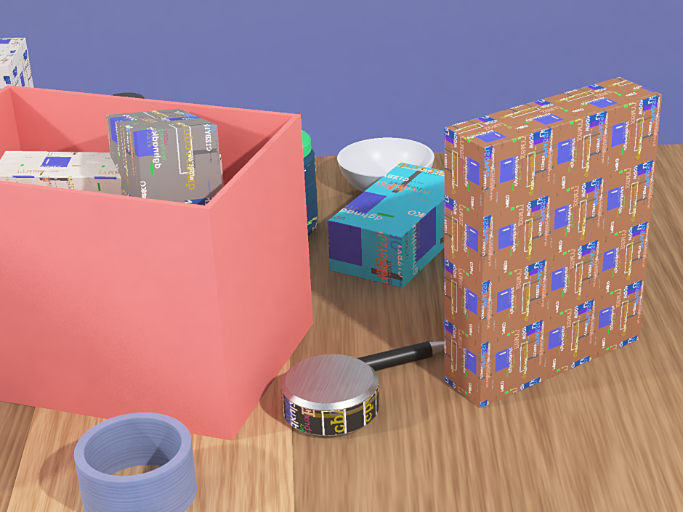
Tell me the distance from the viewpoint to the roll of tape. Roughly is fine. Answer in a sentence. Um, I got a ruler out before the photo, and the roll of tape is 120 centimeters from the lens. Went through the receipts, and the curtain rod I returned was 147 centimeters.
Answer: The camera is 120 centimeters from the roll of tape.
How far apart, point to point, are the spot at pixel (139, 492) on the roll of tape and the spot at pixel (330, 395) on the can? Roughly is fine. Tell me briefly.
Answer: Straight line: 24 centimeters.
